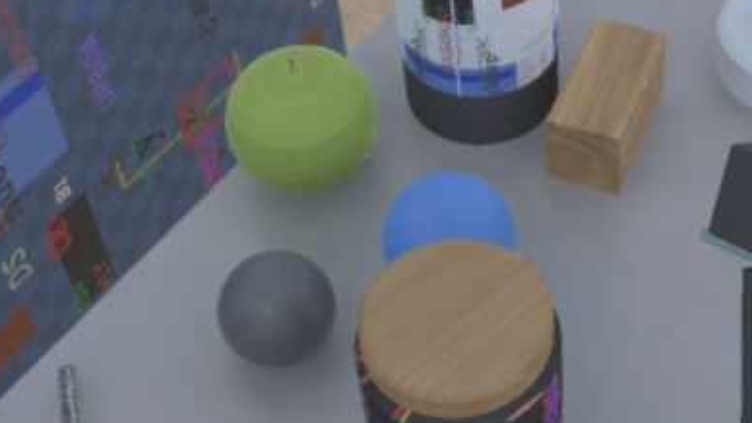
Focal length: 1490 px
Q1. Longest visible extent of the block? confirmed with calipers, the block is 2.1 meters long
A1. That 2.1 meters doesn't fit this picture. I'd estimate 0.093 meters.

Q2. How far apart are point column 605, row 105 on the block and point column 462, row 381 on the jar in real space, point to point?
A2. approximately 0.245 meters

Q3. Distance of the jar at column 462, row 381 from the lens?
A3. approximately 0.573 meters

